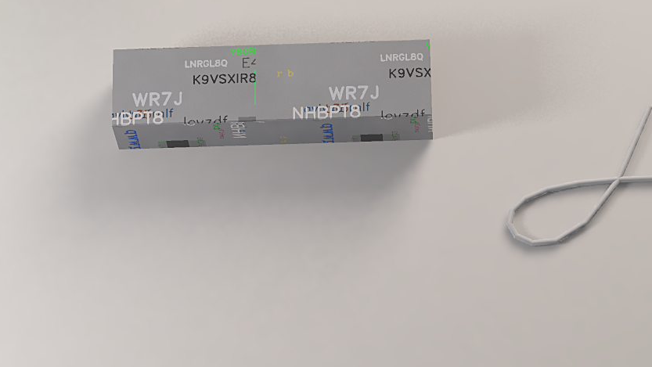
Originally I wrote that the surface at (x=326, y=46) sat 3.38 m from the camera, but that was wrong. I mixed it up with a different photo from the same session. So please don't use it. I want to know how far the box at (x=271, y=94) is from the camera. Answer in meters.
1.61 m
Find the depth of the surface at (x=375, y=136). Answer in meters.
1.63 m
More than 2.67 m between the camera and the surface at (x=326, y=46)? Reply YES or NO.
NO
